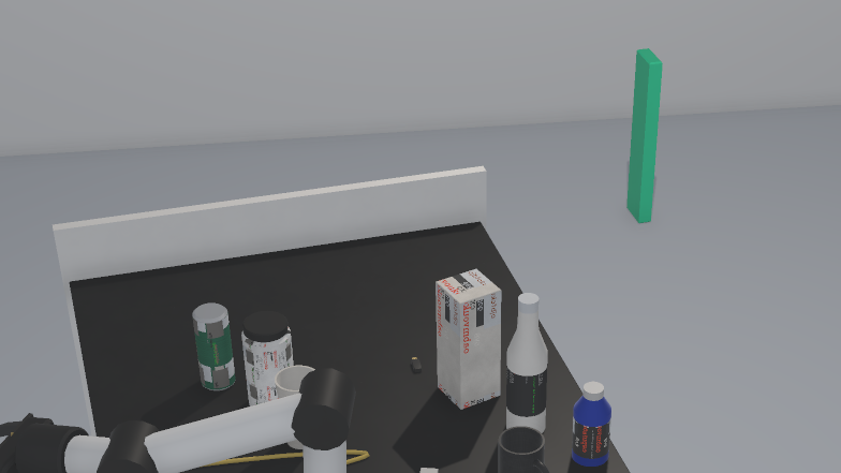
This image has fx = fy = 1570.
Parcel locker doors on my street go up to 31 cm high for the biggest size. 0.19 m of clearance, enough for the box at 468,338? yes
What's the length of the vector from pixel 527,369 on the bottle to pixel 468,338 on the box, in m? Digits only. 0.12
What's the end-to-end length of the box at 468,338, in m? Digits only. 0.21
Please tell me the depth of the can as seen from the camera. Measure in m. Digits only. 2.4
